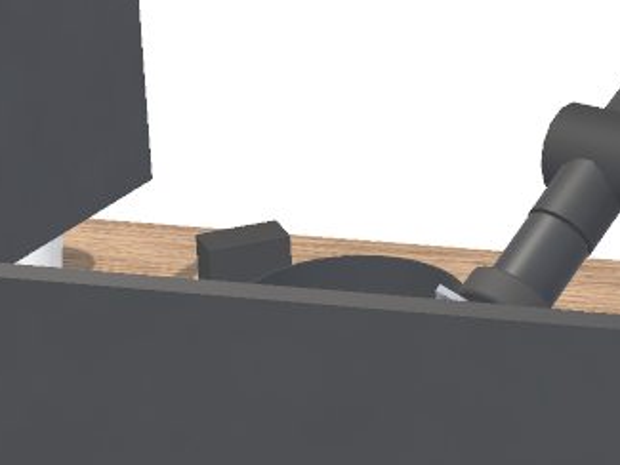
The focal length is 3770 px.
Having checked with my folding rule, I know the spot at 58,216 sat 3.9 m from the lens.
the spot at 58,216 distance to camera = 3.9 m.
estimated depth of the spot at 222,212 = 4.61 m.
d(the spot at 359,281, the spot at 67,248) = 0.5 m.
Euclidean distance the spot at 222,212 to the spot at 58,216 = 0.73 m.
